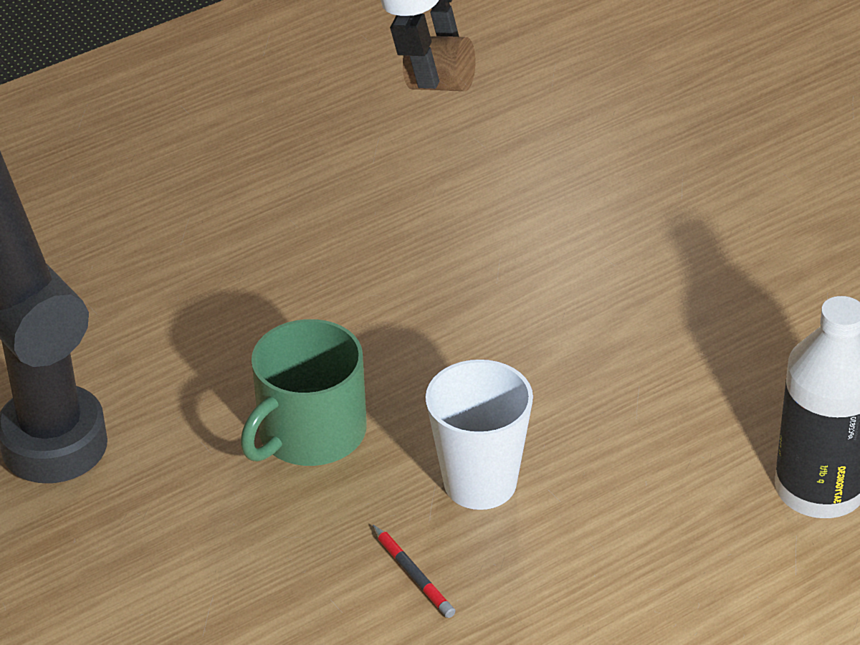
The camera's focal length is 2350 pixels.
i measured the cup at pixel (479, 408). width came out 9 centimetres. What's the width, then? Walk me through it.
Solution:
Physical span ~ 9.0 cm, as given
Answer: 9.0 cm
